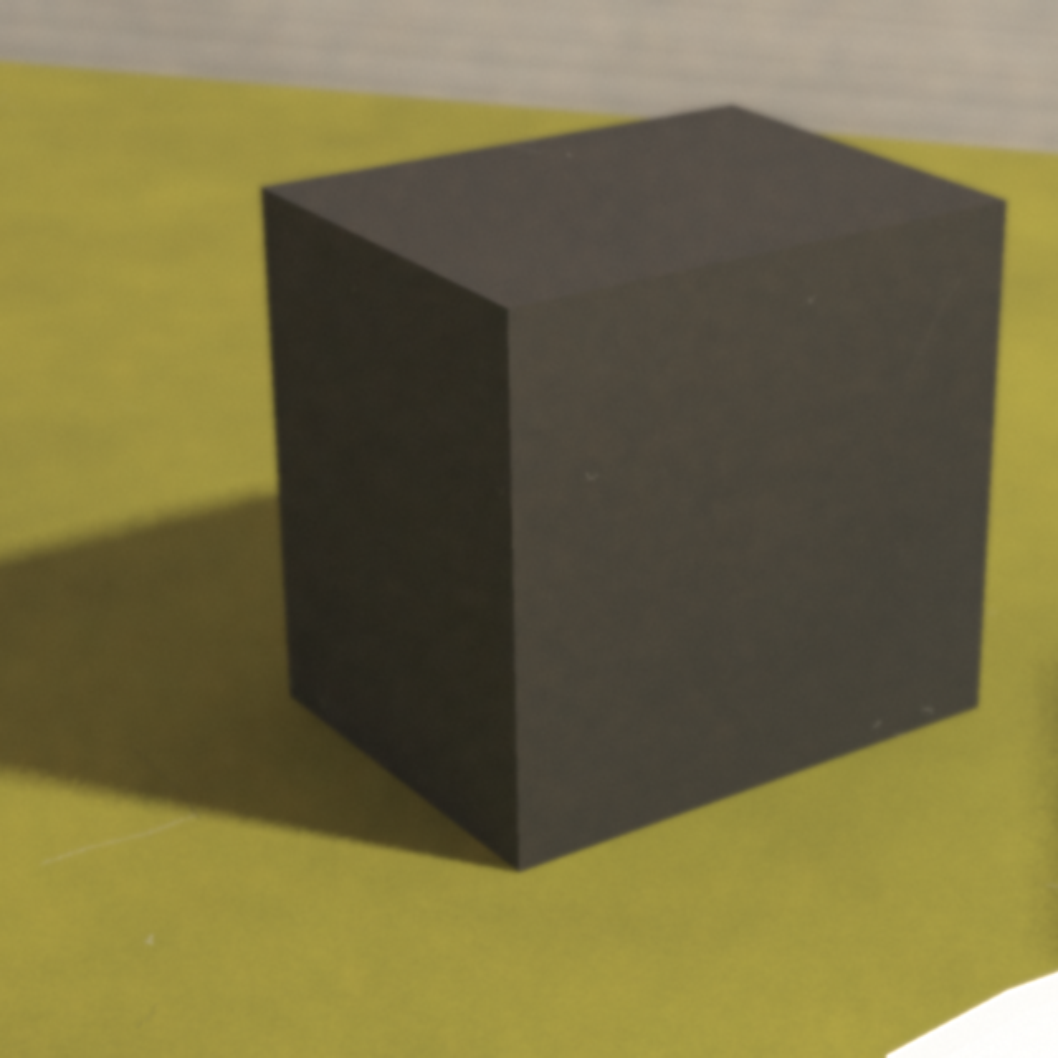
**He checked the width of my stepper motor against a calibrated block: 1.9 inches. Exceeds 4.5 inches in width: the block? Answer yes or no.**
No.

